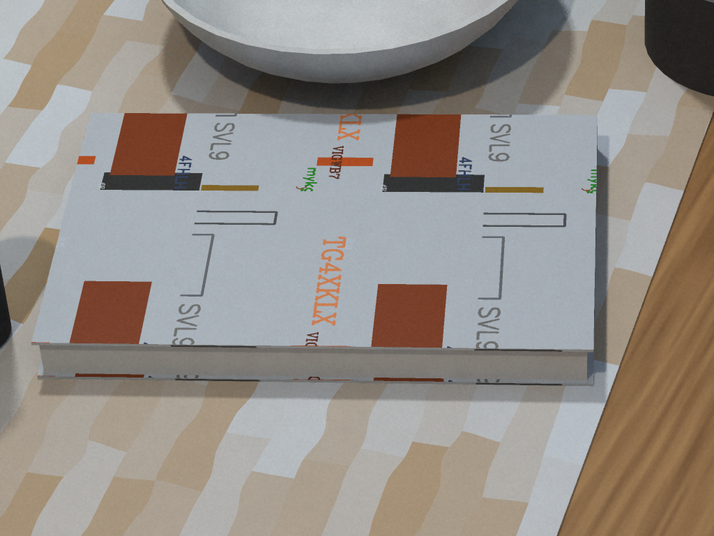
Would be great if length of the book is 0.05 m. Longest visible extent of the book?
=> That's around 0.18 m.
